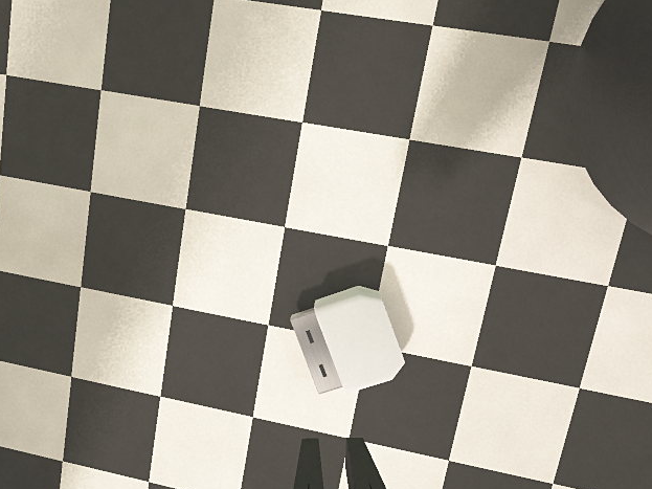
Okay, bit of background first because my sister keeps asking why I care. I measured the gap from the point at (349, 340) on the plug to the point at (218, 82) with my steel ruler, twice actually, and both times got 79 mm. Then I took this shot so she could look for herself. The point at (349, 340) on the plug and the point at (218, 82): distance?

79 mm

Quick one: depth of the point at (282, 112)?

approx. 128 mm

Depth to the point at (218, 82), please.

approx. 128 mm

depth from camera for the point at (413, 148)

approx. 128 mm

